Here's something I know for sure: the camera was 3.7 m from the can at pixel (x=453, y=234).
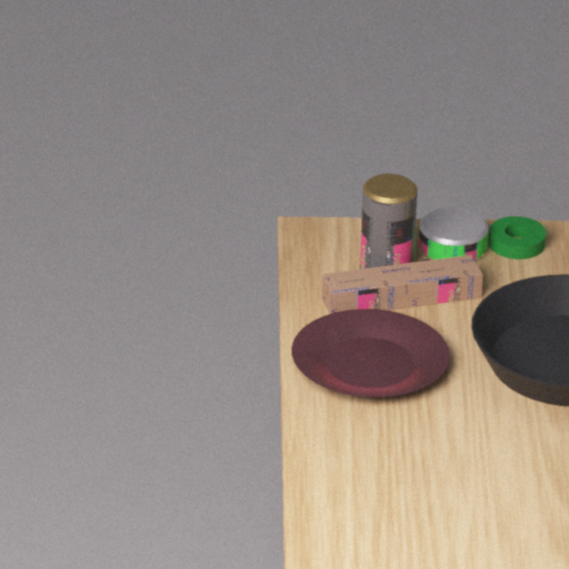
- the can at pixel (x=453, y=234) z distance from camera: 3.7 m
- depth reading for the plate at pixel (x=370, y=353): 3.6 m
